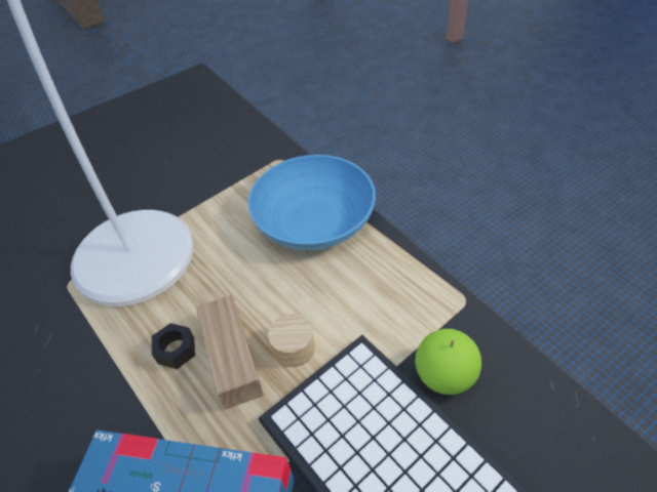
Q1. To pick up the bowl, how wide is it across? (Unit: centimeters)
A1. The bowl: about 15.1 cm.

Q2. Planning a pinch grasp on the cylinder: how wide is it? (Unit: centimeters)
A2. I'd put it at 4.2 cm.

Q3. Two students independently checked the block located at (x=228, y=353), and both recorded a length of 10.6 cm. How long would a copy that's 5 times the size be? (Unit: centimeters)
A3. It works out to 53 cm.

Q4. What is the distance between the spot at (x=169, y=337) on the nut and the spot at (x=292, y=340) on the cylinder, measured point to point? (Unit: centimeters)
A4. I get 13.4 cm.

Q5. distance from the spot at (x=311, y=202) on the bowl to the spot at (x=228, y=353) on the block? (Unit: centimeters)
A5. It comes to 24.3 cm.

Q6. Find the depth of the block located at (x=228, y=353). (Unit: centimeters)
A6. 48 cm.

